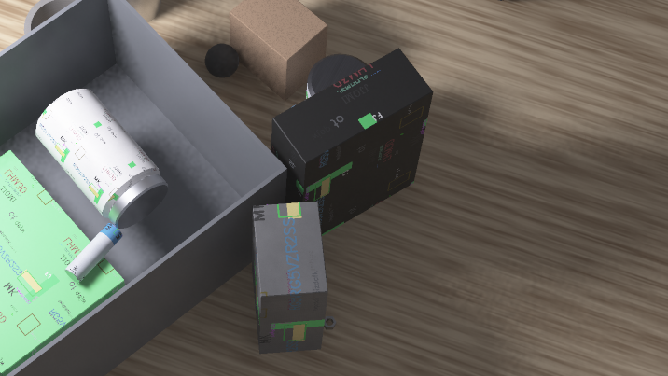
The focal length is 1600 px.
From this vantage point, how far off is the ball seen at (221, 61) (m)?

Around 1.84 meters.

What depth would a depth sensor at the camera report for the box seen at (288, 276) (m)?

Around 1.59 meters.

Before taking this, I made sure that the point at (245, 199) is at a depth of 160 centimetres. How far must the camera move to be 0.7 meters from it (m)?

0.9 meters.

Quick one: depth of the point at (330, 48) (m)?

Around 1.88 meters.

